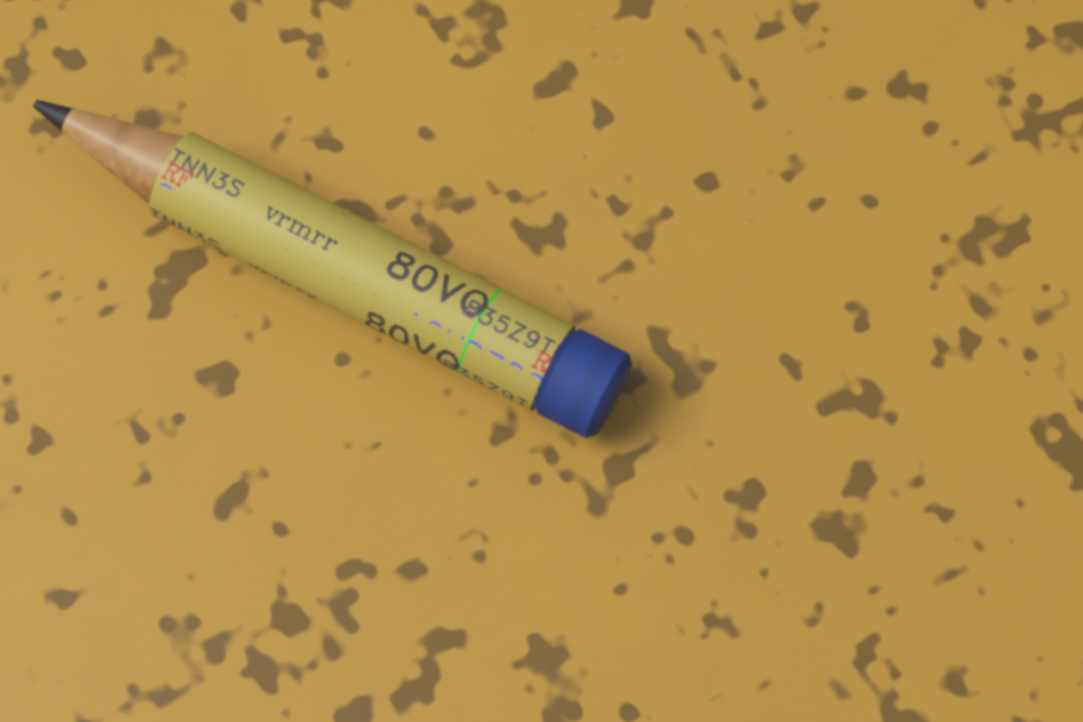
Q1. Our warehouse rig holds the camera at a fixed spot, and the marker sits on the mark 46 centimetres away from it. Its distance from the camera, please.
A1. 46 centimetres from the camera.

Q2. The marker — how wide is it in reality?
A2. 1.3 centimetres

